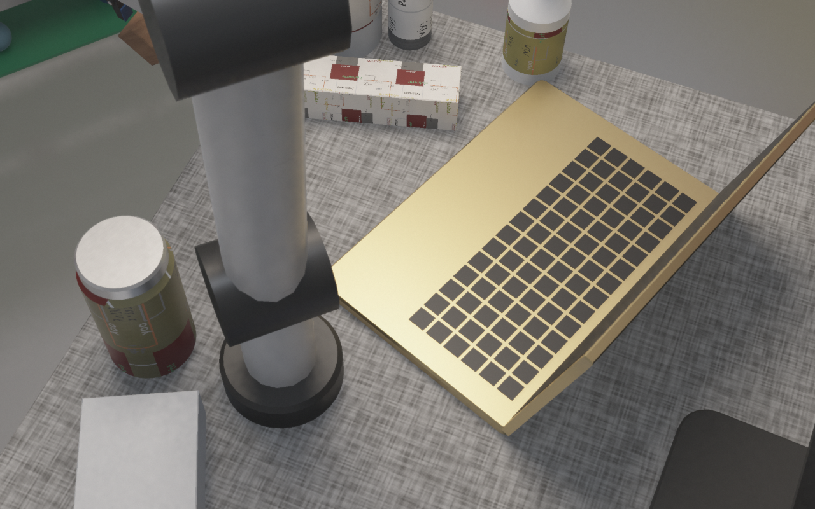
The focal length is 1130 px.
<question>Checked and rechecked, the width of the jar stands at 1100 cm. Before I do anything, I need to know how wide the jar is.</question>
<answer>I think there's been a mix-up: it looks like 6.9 cm, not 1100 cm.</answer>
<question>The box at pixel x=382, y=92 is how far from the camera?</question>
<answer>103.5 cm</answer>
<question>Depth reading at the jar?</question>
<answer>81.5 cm</answer>
